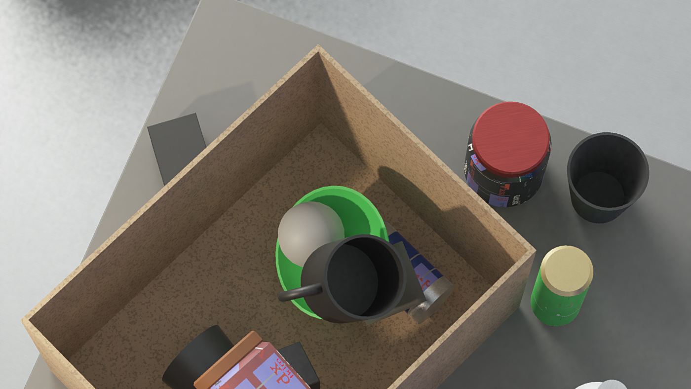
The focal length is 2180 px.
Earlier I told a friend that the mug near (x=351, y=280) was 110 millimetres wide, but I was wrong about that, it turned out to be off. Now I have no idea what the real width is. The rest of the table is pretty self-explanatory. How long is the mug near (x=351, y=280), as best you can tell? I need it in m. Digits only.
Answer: 0.12
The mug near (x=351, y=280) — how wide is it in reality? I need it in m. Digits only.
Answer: 0.08
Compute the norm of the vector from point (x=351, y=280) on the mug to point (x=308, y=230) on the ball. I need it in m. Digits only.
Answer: 0.07
